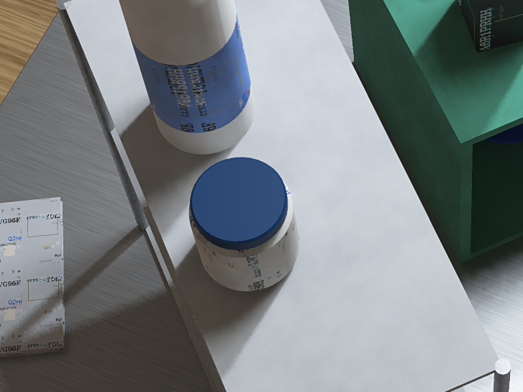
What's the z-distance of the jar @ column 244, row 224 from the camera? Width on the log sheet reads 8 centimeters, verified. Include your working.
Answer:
Physical size = 8.0 cm, as given
Opposite edges: (193, 234), (294, 214)
Size in pixels = sqrt((294 - 193)**2 + (234 - 214)**2) = 103 px
Focal length ~ 1800 px
Depth = focal length * physical size / size in pixels = 1800 * 8.0 / 103 = 139.8 cm
